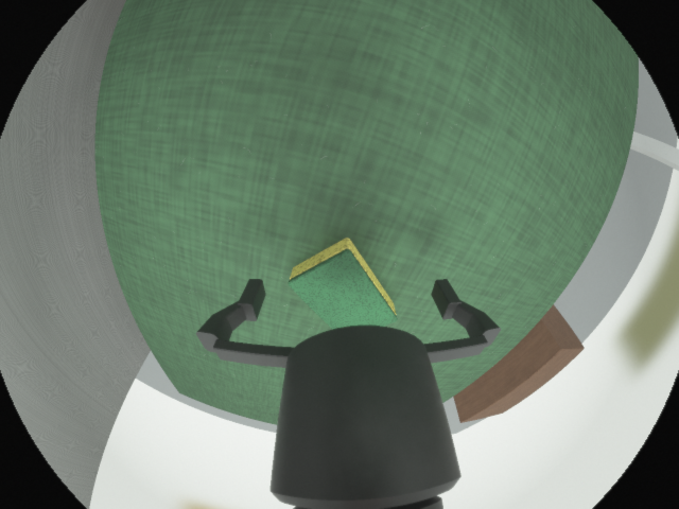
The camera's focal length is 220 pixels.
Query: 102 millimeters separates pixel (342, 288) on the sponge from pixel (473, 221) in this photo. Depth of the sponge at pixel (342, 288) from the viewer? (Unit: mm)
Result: 141
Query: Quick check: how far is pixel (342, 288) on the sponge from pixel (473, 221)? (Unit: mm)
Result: 102
